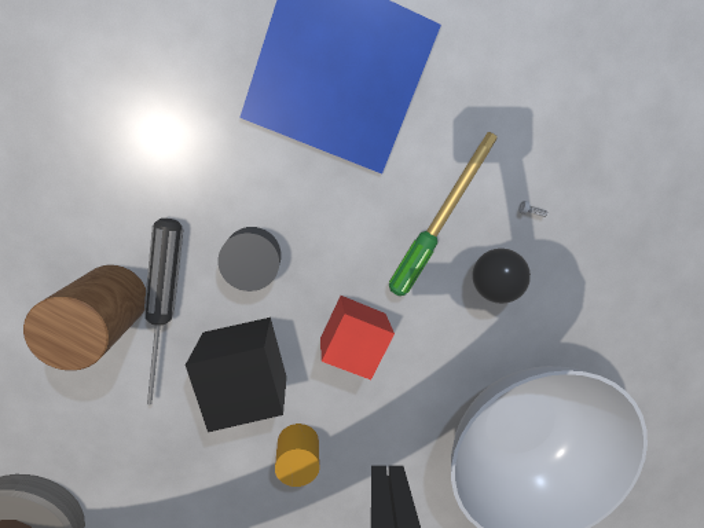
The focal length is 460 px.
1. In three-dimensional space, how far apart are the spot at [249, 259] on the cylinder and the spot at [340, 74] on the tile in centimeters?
13
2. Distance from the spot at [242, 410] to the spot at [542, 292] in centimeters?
24
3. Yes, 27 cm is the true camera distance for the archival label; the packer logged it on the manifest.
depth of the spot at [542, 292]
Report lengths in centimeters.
36
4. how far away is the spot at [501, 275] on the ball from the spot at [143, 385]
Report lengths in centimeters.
28
